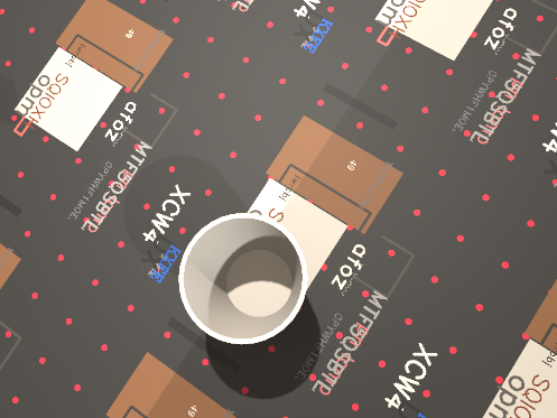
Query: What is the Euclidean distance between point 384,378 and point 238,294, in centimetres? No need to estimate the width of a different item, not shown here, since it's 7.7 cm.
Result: The distance is about 12.2 cm.
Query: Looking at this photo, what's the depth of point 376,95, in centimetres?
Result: It's roughly 43.1 cm from the lens.
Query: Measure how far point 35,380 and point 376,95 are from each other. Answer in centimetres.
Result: ~34.6 cm
